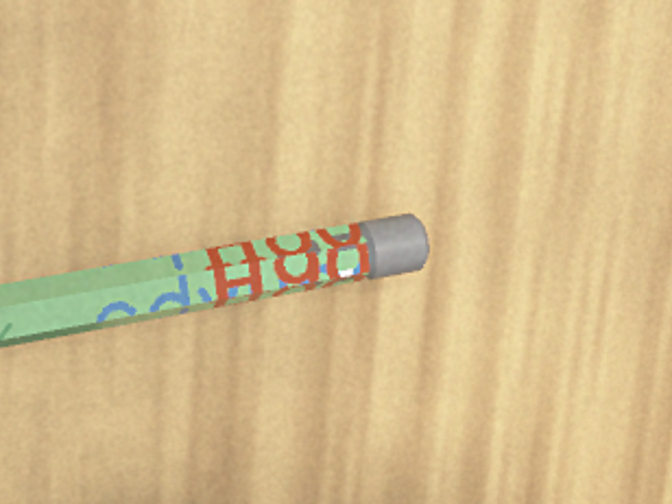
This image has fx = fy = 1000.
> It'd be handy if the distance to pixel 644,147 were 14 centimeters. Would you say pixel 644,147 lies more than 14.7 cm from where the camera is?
Yes
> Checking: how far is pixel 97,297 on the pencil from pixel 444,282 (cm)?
5.8
